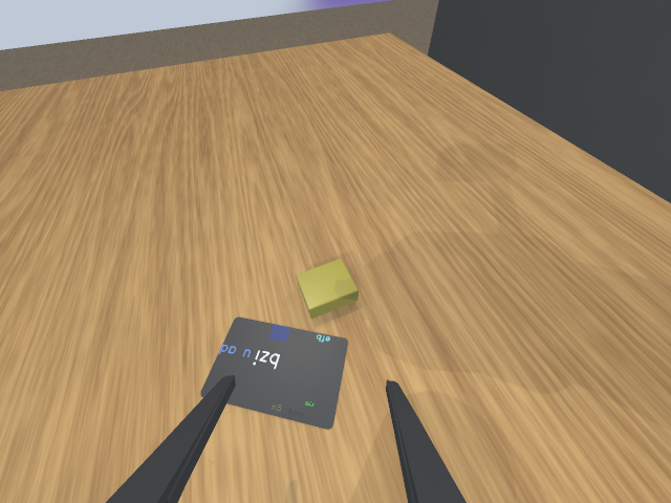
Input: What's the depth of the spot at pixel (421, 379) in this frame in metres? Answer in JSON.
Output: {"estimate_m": 0.166}
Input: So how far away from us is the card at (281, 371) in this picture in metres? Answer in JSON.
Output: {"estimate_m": 0.171}
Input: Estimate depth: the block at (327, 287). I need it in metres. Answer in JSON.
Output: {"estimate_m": 0.189}
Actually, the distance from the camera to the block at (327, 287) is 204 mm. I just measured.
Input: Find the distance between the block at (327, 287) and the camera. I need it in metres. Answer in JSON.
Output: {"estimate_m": 0.204}
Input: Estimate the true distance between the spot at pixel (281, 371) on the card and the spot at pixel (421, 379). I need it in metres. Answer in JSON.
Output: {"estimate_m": 0.098}
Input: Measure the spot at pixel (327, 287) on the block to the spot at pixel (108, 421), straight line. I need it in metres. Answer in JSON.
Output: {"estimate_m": 0.168}
